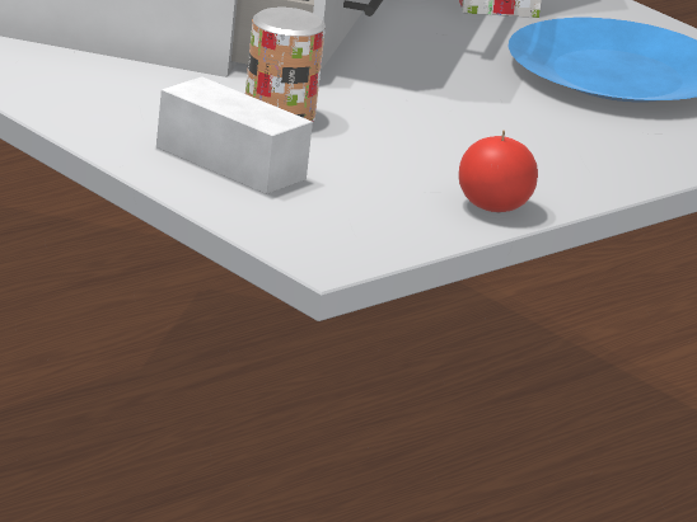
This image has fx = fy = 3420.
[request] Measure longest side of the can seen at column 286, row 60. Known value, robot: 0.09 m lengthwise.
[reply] 0.09 m
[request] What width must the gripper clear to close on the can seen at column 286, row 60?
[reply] 0.06 m
